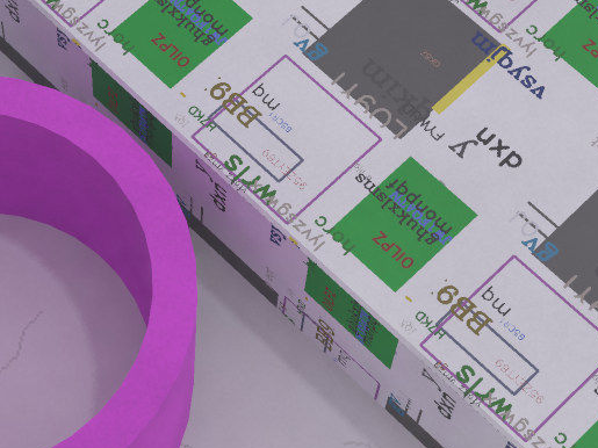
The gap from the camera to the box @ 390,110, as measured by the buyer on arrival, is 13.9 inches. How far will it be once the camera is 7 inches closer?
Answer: That would be 6.9 inches.
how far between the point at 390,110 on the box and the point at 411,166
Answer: I get 0.4 inches.
